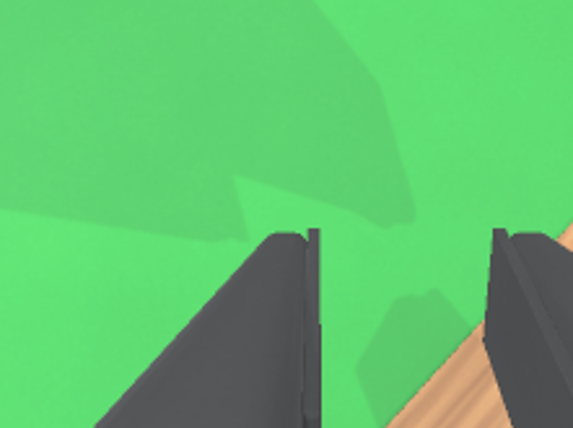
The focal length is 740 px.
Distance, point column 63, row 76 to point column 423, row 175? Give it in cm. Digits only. 5.2
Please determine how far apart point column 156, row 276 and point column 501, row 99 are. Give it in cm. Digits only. 5.4
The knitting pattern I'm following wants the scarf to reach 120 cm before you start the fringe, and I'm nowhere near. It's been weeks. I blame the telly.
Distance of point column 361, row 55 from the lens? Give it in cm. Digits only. 10.4
